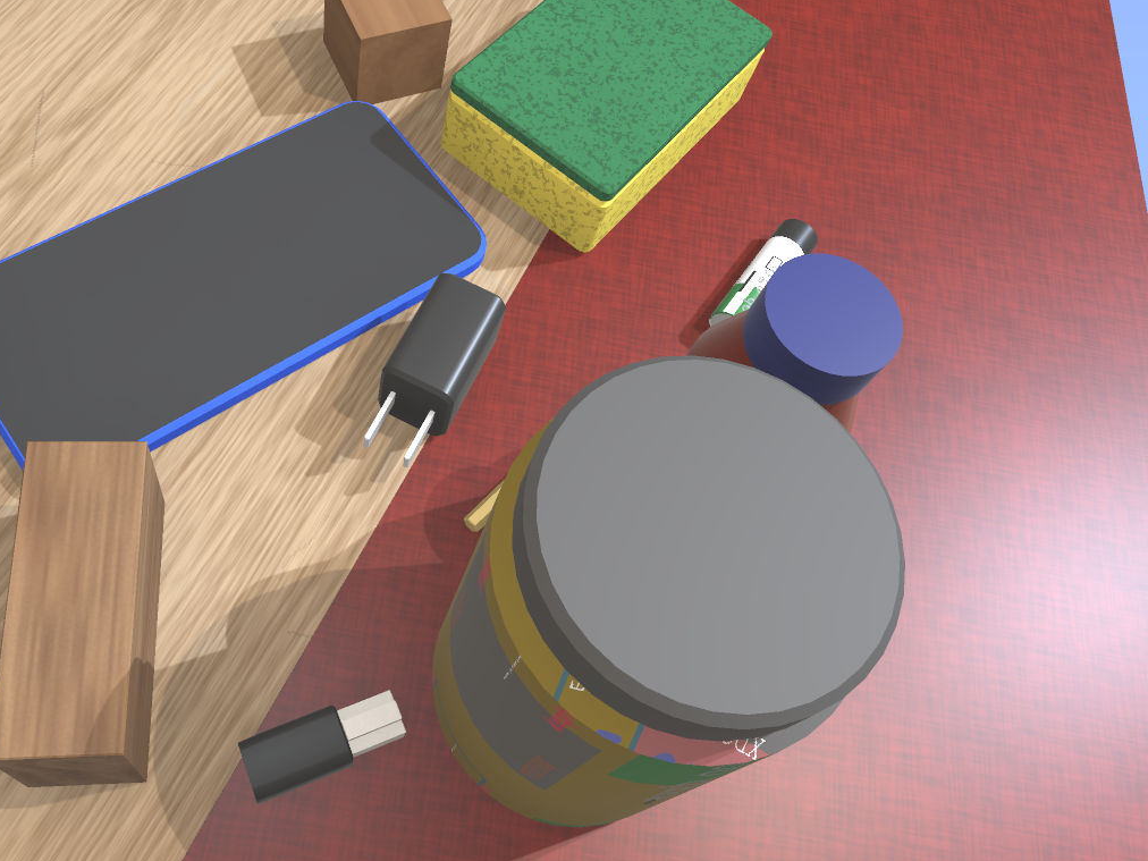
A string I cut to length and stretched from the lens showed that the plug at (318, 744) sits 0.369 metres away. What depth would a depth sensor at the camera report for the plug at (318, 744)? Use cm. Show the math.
Distance ≈ 36.9 cm (your figure)
No estimate is needed, so the answer is 36.9 cm.
